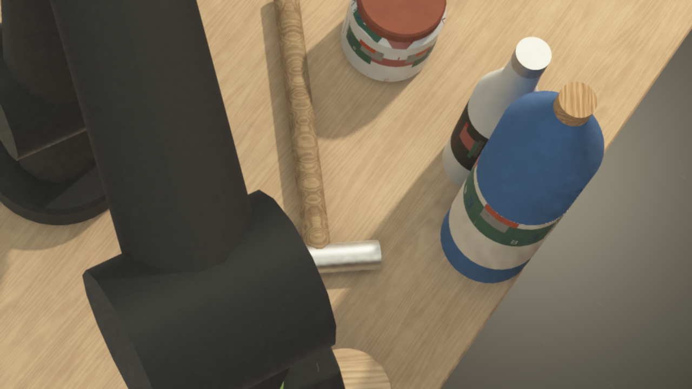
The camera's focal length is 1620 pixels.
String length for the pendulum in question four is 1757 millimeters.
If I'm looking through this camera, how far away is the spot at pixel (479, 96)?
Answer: about 1395 millimeters
